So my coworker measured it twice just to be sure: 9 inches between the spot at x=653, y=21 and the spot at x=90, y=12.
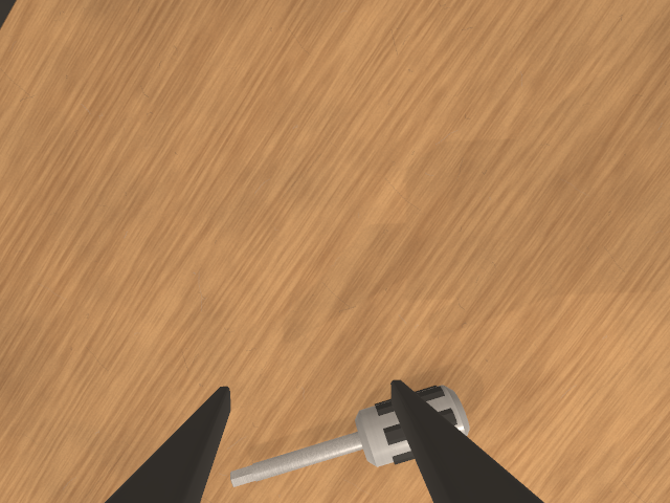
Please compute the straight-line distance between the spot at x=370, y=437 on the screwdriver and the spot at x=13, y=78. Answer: 8.1 inches
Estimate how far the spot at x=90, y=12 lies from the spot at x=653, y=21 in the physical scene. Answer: 9 inches
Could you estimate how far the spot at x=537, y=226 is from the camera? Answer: 7.3 inches
